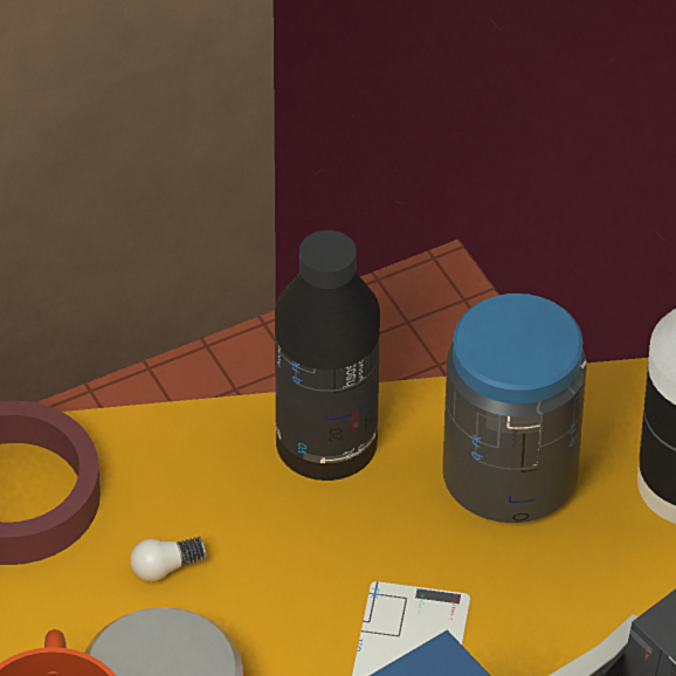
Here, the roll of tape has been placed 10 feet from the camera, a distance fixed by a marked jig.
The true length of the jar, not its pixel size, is 0.6 feet.
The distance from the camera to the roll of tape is 10 feet.
